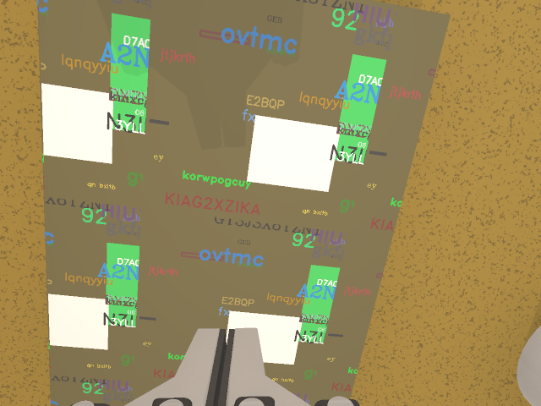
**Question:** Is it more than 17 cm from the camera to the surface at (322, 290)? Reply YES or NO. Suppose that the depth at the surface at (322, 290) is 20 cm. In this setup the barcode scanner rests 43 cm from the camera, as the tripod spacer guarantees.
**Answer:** YES

